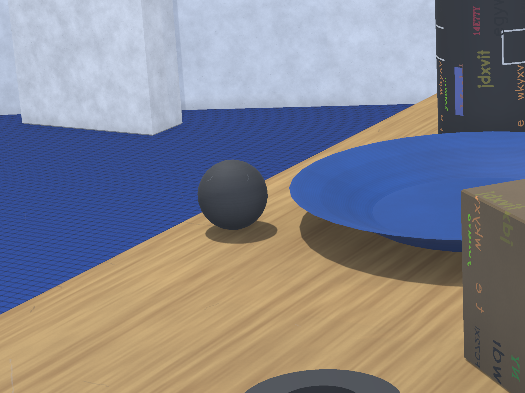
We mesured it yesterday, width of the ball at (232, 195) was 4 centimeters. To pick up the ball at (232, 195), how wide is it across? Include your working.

Physical size = 4.0 cm (given)
Answer: 4.0 cm
